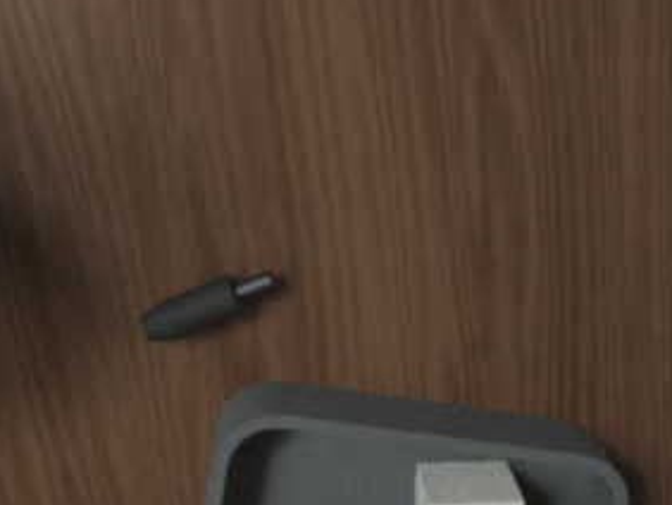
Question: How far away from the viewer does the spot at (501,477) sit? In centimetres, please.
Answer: around 30.2 cm

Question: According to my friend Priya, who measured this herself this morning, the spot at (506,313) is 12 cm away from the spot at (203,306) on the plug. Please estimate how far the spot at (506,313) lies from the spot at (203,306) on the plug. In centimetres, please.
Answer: 12 cm

